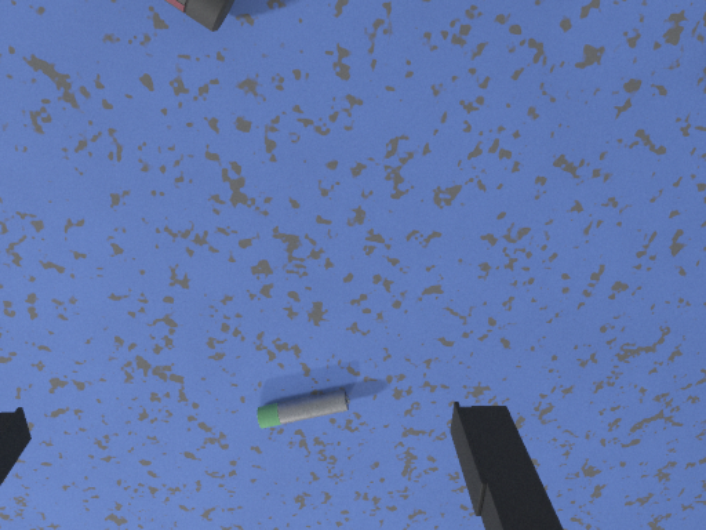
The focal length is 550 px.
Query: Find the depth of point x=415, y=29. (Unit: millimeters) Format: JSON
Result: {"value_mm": 198}
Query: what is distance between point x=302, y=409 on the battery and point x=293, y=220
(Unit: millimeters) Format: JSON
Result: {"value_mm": 95}
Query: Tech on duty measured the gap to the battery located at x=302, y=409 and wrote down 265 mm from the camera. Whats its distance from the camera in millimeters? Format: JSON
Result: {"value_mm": 265}
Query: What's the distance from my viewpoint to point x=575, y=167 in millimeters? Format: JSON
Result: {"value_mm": 227}
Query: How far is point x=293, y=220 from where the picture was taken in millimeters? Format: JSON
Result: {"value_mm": 229}
